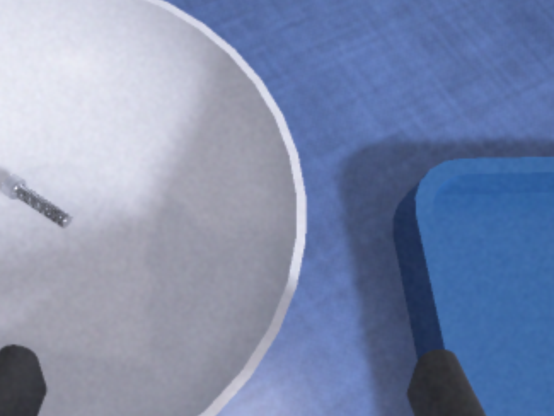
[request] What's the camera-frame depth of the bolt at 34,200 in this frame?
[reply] 18.7 cm
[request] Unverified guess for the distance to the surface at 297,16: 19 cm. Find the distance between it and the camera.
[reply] 26.8 cm
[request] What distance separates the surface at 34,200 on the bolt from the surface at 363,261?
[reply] 13.6 cm
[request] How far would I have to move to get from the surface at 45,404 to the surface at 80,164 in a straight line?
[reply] 9.8 cm
